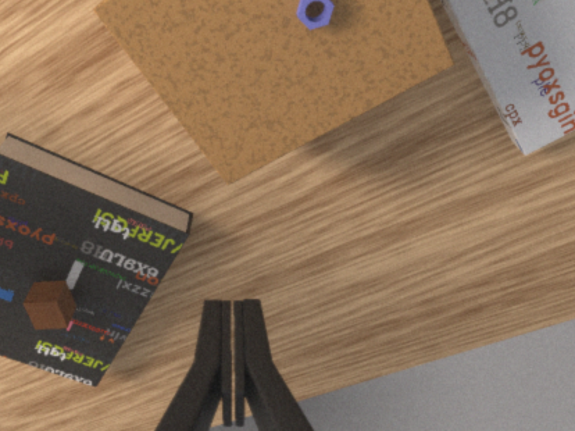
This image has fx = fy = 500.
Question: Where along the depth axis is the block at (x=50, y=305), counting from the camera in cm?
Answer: about 34 centimeters

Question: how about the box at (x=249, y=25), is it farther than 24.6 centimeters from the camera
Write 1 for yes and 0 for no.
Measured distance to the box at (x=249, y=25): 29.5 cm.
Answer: 1

